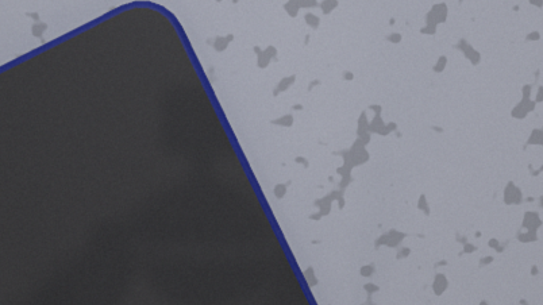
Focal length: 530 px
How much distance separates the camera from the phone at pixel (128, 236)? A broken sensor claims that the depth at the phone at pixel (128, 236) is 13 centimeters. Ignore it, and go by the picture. ~12.6 centimeters
